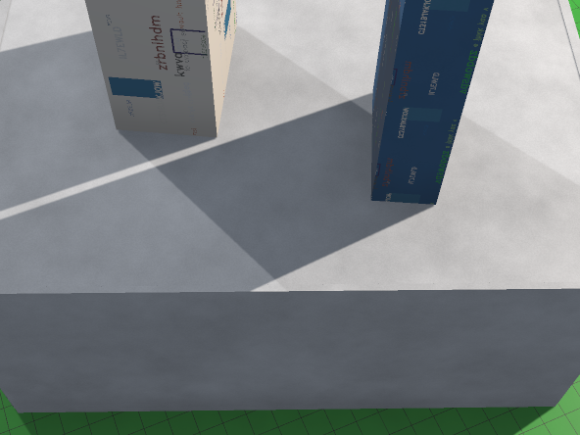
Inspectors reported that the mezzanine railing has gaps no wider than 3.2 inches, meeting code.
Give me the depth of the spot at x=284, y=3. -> 22.6 inches
